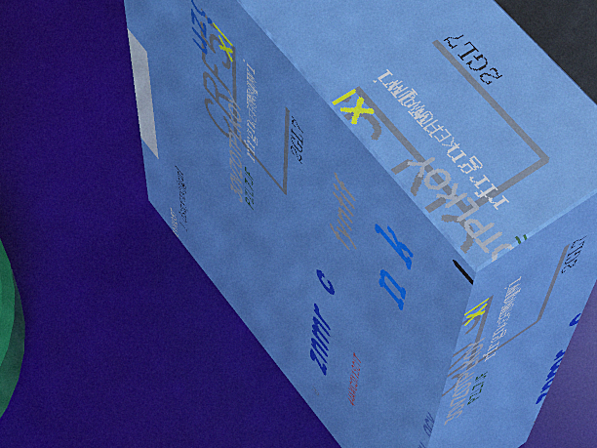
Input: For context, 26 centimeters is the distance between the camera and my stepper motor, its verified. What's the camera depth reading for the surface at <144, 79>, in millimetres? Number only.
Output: 503
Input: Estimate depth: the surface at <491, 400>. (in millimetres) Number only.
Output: 459
